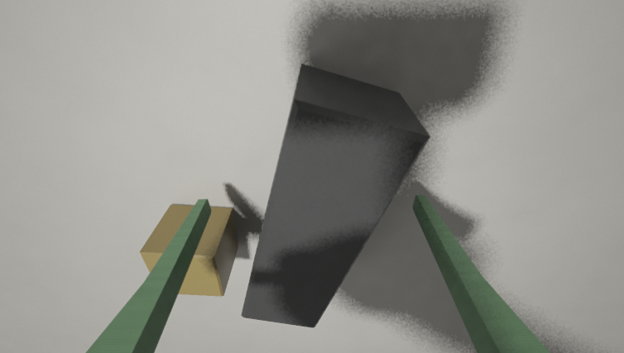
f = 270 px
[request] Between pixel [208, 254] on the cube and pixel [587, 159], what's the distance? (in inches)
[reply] 6.4 in
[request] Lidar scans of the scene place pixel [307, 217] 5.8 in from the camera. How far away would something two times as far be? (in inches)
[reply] 11.6 in
